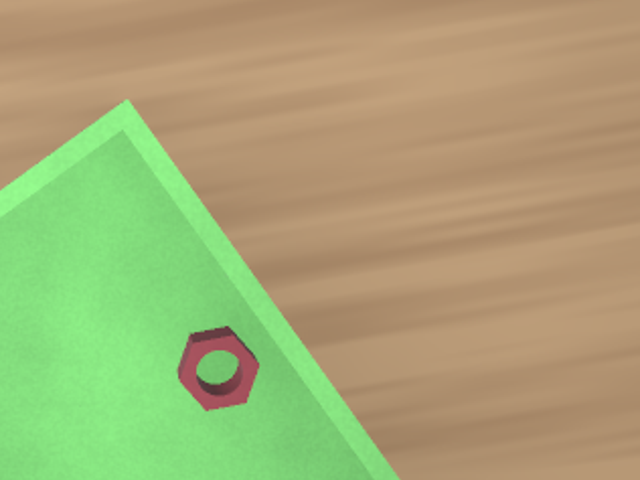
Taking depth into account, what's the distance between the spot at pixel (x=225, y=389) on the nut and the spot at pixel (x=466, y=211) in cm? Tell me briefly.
approx 5.7cm
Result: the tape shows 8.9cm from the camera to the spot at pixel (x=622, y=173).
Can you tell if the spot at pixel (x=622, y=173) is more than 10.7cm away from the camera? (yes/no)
no
